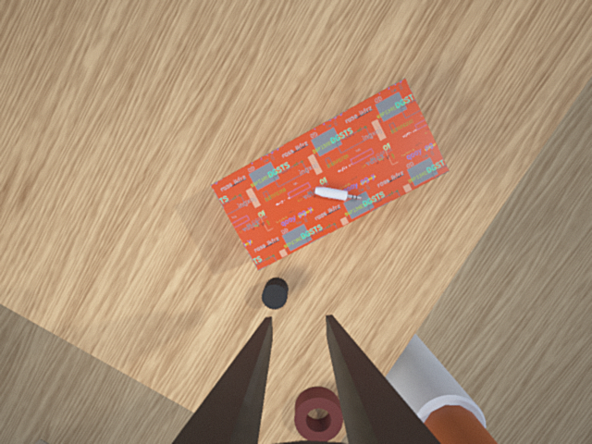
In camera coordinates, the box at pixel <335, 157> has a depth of 23 centimetres.
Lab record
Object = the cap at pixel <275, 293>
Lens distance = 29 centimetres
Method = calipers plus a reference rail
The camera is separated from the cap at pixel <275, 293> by 29 centimetres.
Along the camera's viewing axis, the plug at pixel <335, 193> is 23 centimetres out.
